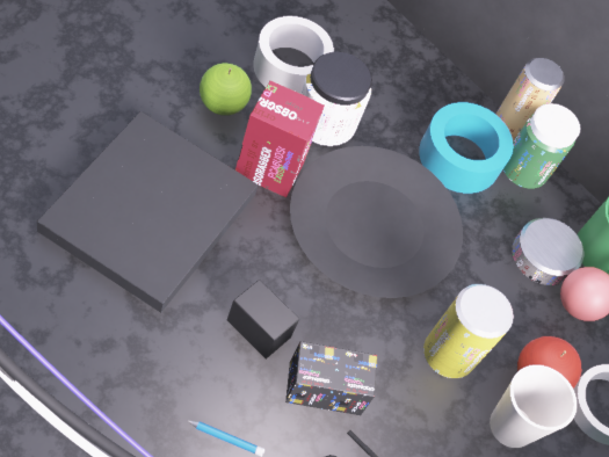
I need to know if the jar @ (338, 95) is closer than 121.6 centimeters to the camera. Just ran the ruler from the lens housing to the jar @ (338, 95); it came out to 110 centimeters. Yes.
